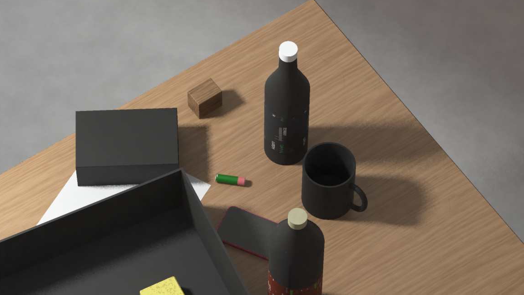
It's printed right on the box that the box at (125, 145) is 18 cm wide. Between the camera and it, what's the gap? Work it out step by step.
Physical size = 18.0 cm, as given
Edge pixels: (75, 148), (178, 145)
Apparent size = sqrt((178 - 75)^2 + (148 - 145)^2) = 103 px
Focal length: about 2320 px
Depth = focal length * physical size / apparent size = 2320 * 18.0 / 103 = 405.4 cm
